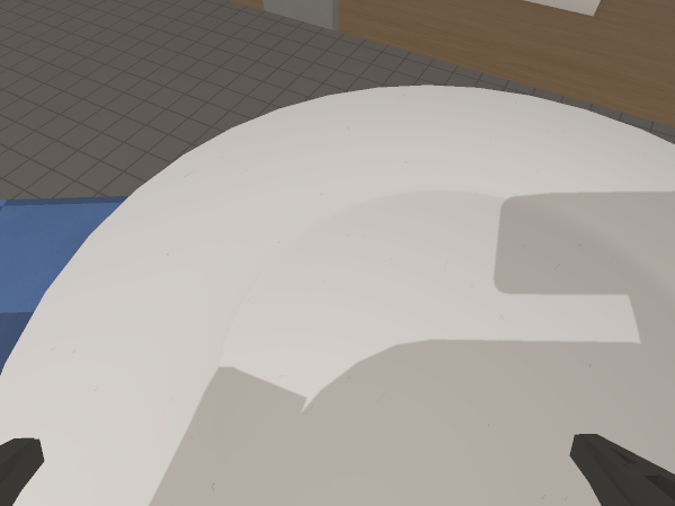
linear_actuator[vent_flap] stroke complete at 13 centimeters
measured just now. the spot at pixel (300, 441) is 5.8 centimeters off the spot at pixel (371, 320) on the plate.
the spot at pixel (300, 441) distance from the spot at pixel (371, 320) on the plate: 5.8 centimeters
